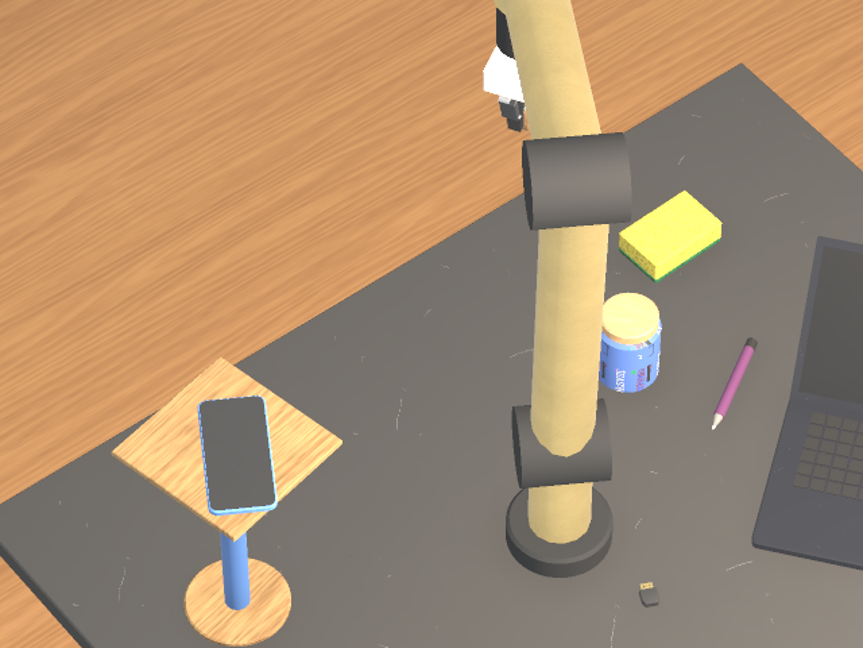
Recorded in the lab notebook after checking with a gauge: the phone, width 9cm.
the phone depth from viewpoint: 575cm
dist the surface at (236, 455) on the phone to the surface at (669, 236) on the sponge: 97cm
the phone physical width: 9cm
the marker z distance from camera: 631cm
